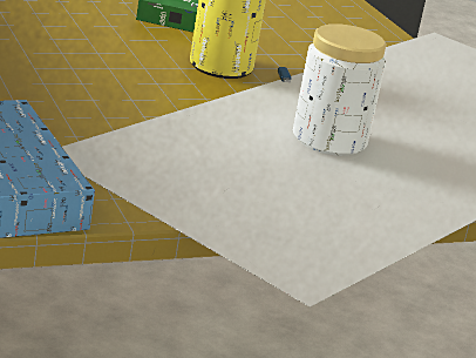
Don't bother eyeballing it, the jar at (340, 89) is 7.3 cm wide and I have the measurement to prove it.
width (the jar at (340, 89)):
7.3 cm
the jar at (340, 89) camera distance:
126 cm
